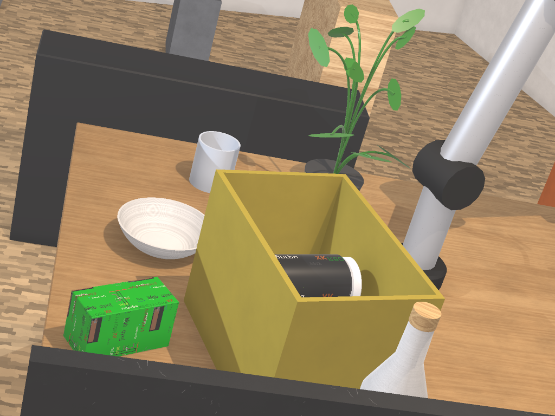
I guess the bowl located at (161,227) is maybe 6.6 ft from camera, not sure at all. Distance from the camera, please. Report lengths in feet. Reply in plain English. The camera sees the bowl located at (161,227) at a depth of 5.5 ft.
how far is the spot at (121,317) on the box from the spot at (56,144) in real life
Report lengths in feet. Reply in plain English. The vector from the spot at (121,317) on the box to the spot at (56,144) has a length of 5 ft.
